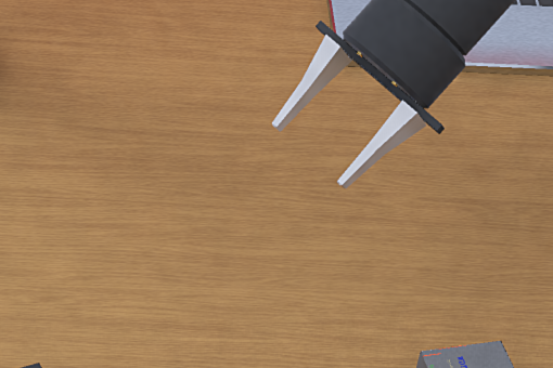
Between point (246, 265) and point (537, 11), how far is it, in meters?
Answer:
About 0.47 m.
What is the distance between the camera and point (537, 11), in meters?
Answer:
About 1.91 m.
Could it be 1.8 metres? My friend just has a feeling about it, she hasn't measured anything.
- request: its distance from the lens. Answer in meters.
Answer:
About 1.91 m.
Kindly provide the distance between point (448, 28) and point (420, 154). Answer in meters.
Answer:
About 0.4 m.
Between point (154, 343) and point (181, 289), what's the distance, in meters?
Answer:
About 0.07 m.
